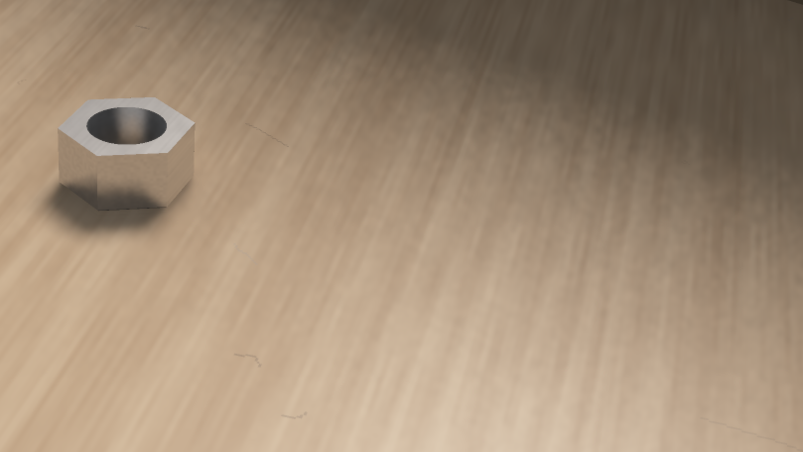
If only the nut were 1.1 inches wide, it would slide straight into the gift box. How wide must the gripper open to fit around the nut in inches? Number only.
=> 0.9
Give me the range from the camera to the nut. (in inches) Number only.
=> 9.7
